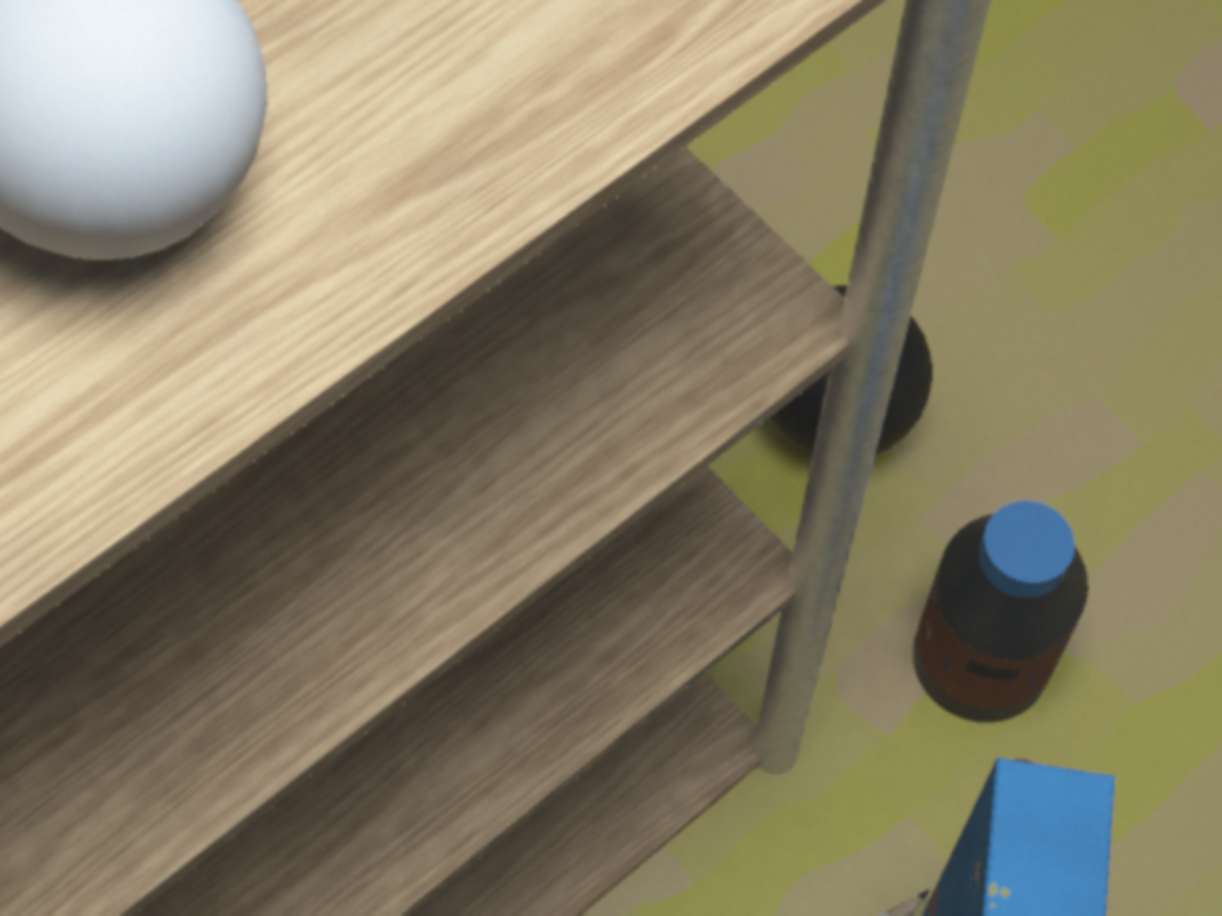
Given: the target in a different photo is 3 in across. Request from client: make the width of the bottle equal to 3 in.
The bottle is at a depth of 32 in.
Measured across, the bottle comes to 2 in.
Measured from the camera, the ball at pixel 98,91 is 15 in away.
